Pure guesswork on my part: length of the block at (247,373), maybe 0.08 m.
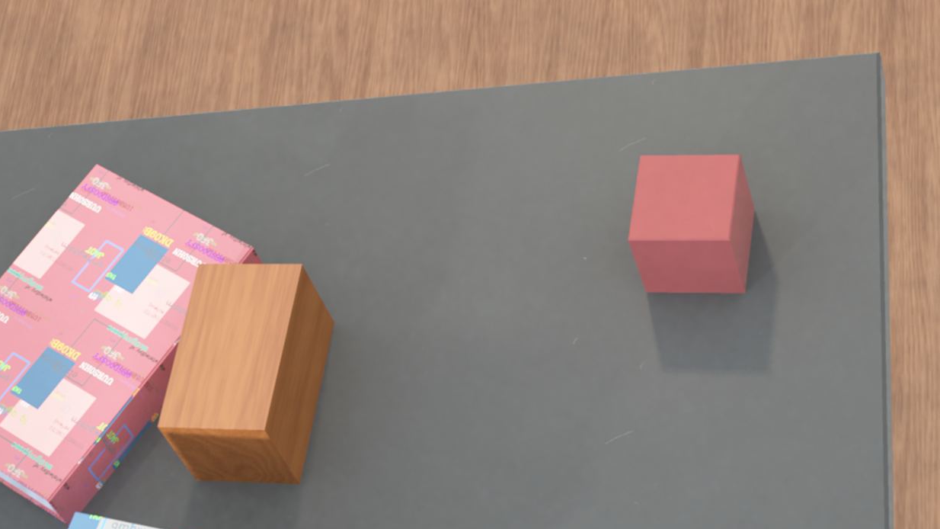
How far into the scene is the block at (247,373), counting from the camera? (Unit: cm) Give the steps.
Real size ≈ 11.5 cm
Edge pixels: (223, 480), (269, 264)
Apparent size = √((269 − 223)² + (480 − 264)²) = 221 px
Focal length ≈ 2420 px
Depth = focal length × real size / apparent size = 2420 × 11.5 / 221 = 125.9 cm
